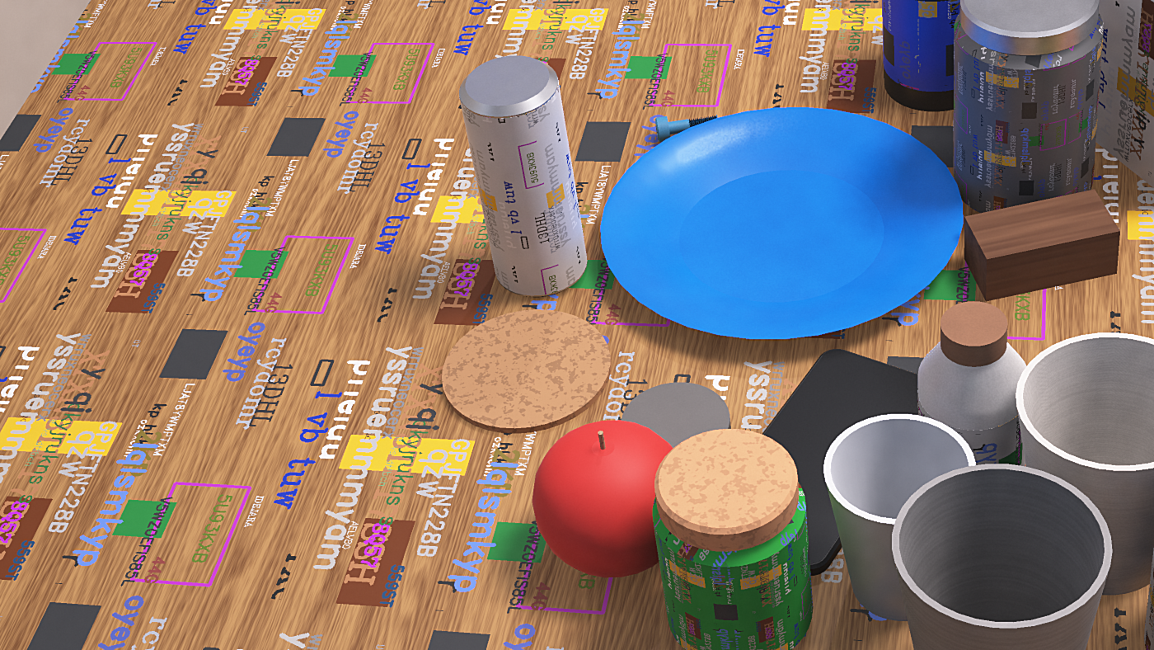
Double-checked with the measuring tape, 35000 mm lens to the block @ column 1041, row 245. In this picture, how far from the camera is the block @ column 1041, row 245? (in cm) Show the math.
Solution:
35000 mm can't be right, so I'll go by the picture.
Real size ≈ 4.8 cm
Opposite edges: (1033, 202), (1051, 287)
Size in the image = √((1051 - 1033)² + (287 - 202)²) = 87 px
Focal length ≈ 1930 px
Distance = focal length · real size / size in the image = 1930 · 4.8 / 87 = 106.5 cm
